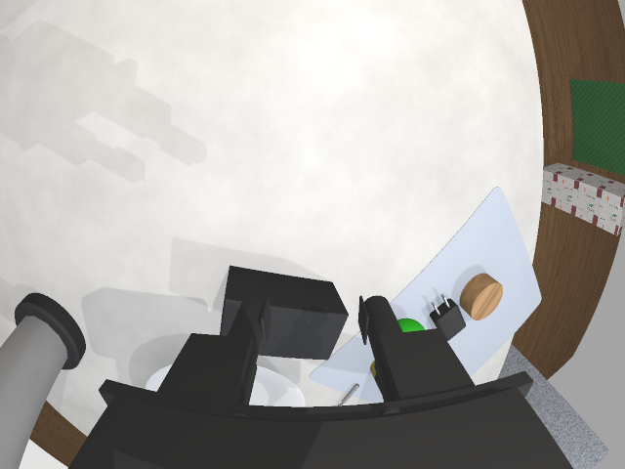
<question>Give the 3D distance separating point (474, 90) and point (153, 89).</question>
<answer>24.9 centimetres.</answer>
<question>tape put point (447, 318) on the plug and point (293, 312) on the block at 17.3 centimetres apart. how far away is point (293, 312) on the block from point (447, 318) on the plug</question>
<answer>17.3 centimetres.</answer>
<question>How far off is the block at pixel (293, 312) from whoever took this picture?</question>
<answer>17.5 centimetres.</answer>
